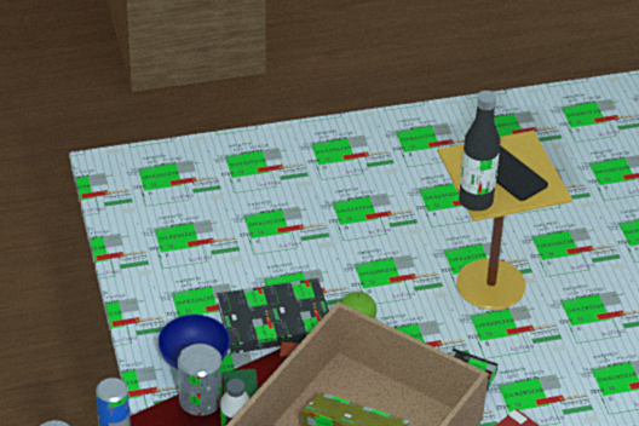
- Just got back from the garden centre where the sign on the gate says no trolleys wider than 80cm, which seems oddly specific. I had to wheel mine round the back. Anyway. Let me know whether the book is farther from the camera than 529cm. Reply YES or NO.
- NO.
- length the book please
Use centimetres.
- Approx. 19cm.
